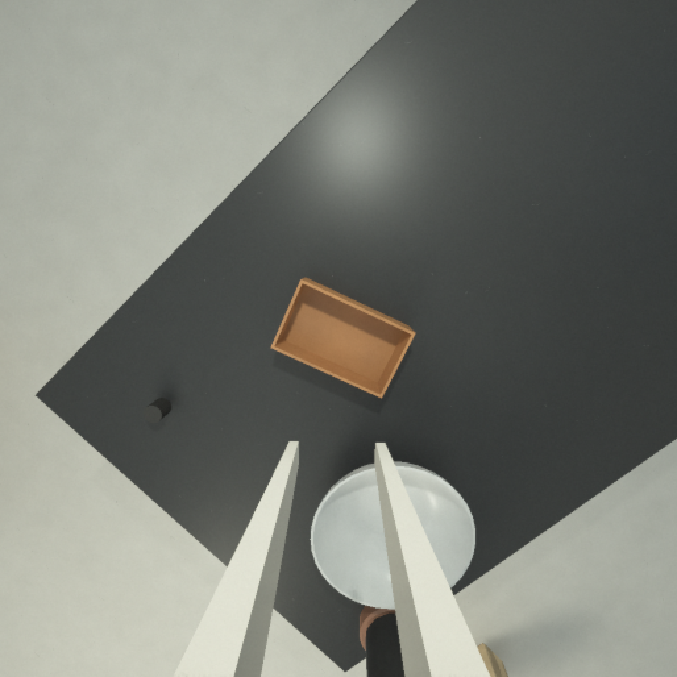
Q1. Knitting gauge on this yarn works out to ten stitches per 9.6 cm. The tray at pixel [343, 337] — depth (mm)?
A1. 385 mm

